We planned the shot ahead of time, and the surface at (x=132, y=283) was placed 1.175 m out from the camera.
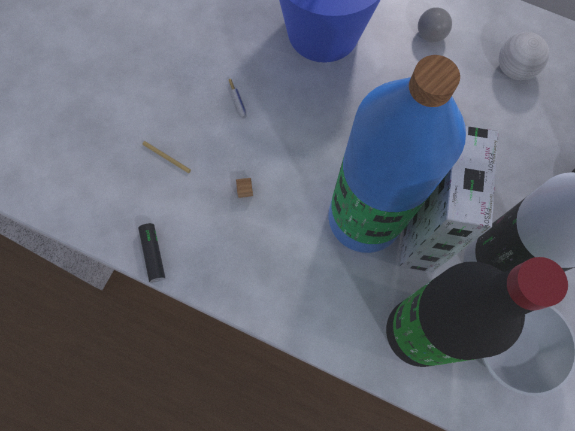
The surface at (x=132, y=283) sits 1.175 m from the camera.
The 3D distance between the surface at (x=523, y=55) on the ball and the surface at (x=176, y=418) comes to 0.915 m.
